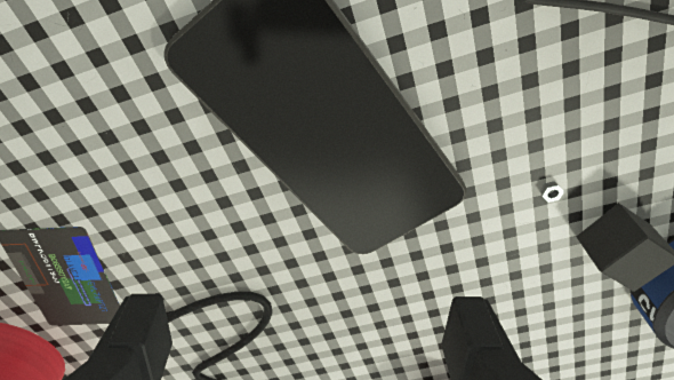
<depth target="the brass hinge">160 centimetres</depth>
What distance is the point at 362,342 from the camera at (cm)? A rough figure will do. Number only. 34
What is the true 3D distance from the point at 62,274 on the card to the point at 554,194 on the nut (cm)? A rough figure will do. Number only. 30
